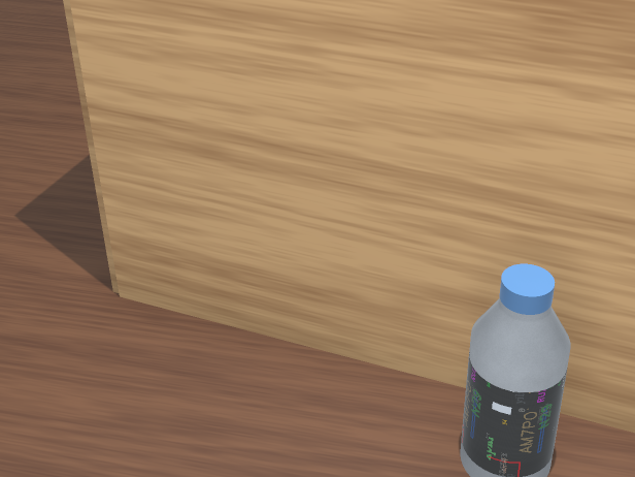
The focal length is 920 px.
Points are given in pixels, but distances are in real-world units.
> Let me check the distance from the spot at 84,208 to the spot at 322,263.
Straight line: 304 millimetres.
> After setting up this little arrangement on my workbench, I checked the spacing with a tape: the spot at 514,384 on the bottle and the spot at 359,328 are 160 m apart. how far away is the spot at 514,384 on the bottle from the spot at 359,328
I think there's been a mix-up: it looks like 160 millimetres, not 160 m.
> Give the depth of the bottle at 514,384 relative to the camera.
The bottle at 514,384 sits about 528 millimetres away.
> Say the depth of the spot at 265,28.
Around 555 millimetres.
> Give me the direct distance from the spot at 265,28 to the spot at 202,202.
151 millimetres
